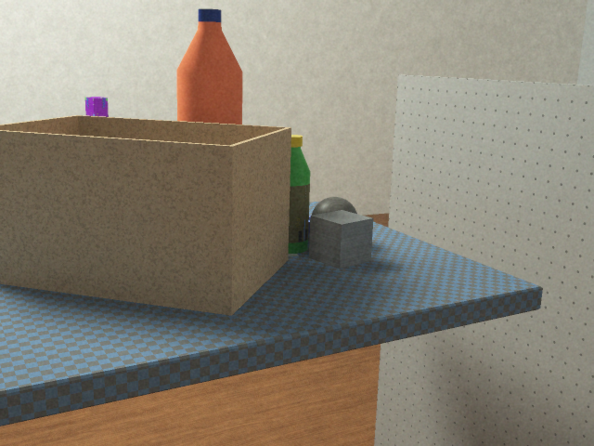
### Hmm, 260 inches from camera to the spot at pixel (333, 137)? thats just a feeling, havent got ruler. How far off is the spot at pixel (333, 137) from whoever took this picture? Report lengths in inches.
190 inches

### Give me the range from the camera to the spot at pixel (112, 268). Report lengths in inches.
27 inches

